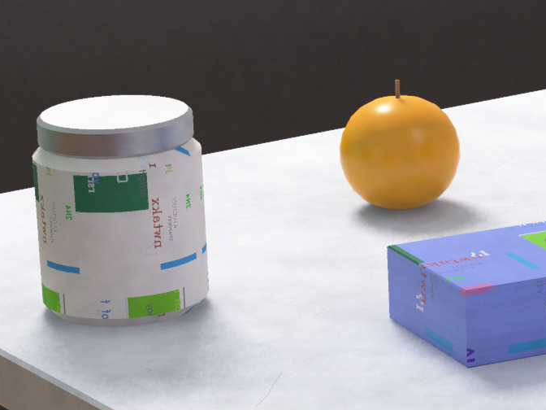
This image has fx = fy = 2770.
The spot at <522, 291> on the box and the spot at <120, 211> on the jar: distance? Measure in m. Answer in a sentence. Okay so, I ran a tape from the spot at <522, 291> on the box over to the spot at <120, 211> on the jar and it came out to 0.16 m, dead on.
The segment joining the spot at <522, 291> on the box and the spot at <120, 211> on the jar has a length of 0.16 m.
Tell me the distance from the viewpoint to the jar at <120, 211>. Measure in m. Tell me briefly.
The depth at the jar at <120, 211> is 1.06 m.
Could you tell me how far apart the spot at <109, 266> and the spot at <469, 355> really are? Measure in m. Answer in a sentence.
Going straight from the spot at <109, 266> to the spot at <469, 355> covers 0.15 m.
